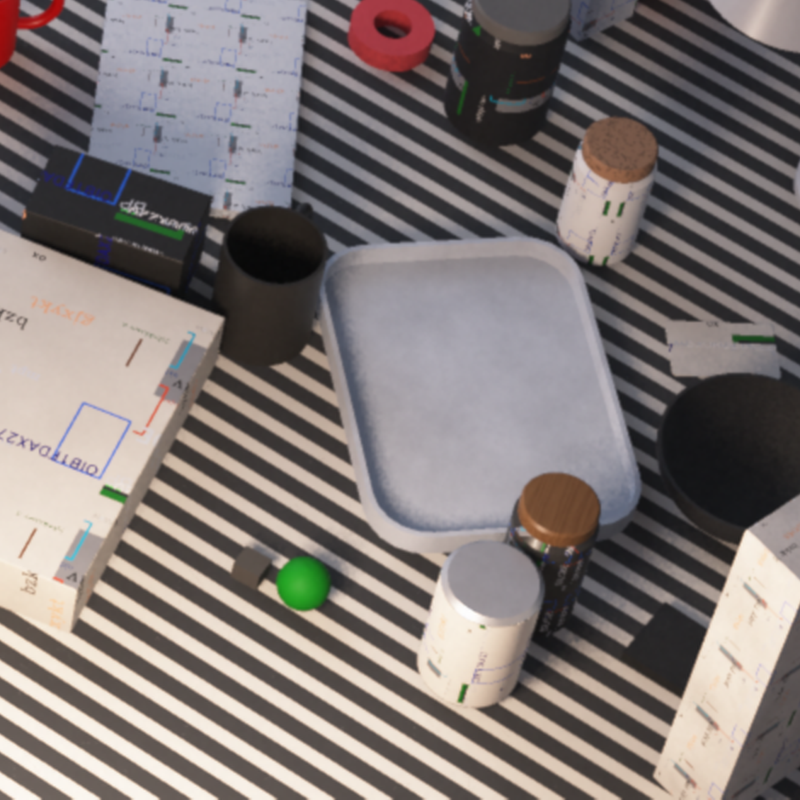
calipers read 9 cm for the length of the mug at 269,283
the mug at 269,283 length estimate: 9 cm
